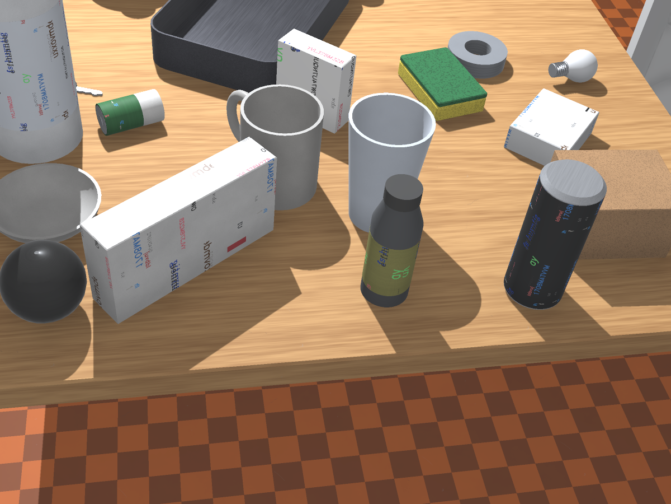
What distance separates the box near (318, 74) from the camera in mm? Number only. 863
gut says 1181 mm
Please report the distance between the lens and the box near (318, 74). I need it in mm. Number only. 863
